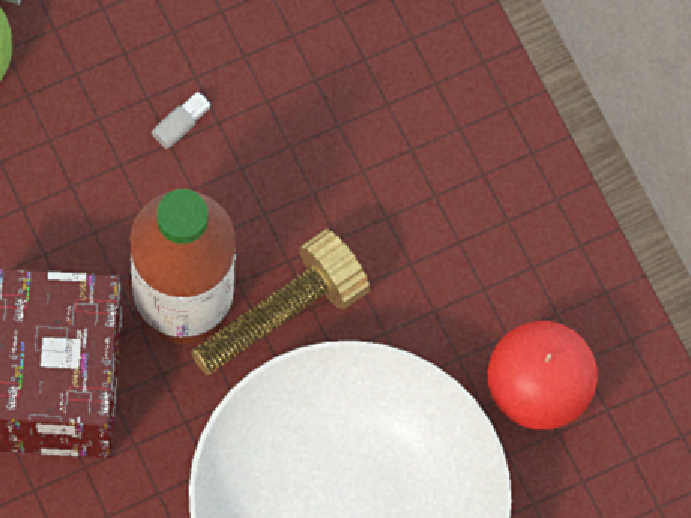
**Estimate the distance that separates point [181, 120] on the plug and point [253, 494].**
0.25 m.

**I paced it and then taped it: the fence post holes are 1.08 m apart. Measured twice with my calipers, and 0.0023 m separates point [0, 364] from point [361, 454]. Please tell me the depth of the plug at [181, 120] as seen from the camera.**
2.09 m.

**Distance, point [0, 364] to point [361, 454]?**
It looks closer to 0.23 m, so I'd double-check that 0.0023 m.

